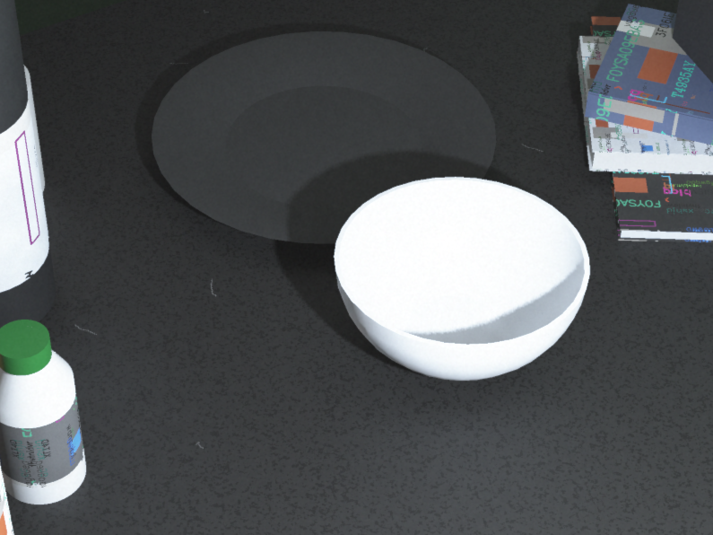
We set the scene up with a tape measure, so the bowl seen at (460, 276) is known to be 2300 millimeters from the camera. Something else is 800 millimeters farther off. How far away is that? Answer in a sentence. That would be 3100 millimeters.
